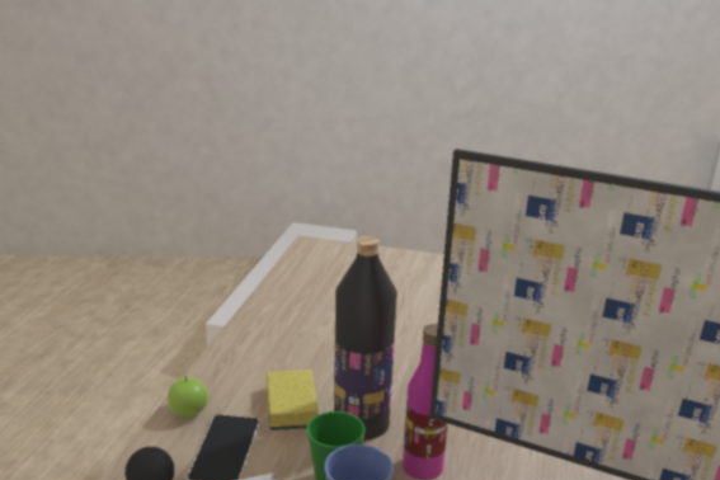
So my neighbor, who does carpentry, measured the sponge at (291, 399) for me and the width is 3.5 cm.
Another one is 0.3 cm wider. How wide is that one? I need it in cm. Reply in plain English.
It works out to 3.8 cm.

